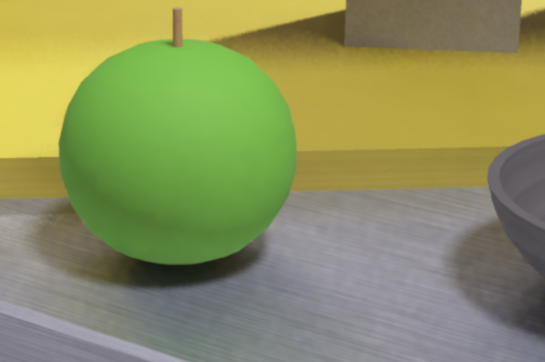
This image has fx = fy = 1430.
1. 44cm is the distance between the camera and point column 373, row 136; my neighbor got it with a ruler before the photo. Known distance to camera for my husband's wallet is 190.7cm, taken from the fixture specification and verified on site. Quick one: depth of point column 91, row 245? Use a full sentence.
Along the camera's viewing axis, point column 91, row 245 is 39.3cm out.
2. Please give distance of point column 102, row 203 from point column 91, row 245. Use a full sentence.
Taking depth into account, point column 102, row 203 and point column 91, row 245 are 3.8cm apart.
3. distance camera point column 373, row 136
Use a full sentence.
The scene depth at point column 373, row 136 is 44cm.
